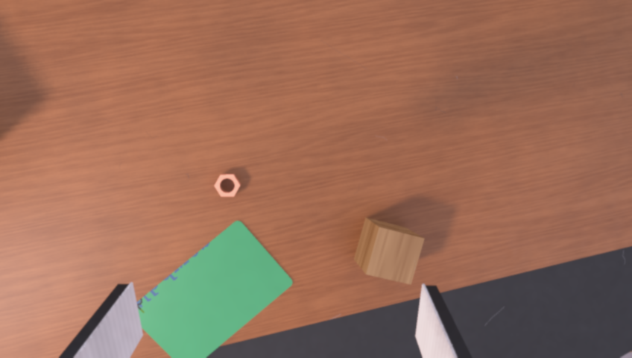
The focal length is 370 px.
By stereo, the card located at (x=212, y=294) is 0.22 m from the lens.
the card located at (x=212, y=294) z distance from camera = 0.22 m
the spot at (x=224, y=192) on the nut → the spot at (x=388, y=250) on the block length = 0.1 m
